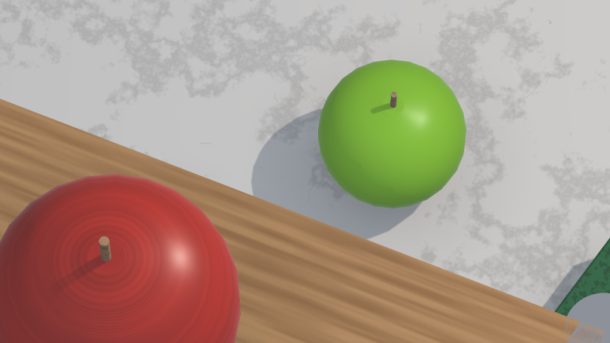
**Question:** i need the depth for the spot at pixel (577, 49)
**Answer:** 1609 millimetres

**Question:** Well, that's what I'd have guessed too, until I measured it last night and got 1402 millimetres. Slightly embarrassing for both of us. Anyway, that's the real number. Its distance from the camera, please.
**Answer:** 1402 millimetres

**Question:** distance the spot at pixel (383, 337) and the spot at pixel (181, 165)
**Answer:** 540 millimetres

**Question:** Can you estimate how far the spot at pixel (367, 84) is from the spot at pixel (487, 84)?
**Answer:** 69 millimetres

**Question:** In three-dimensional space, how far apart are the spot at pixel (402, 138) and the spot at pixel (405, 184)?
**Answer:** 18 millimetres

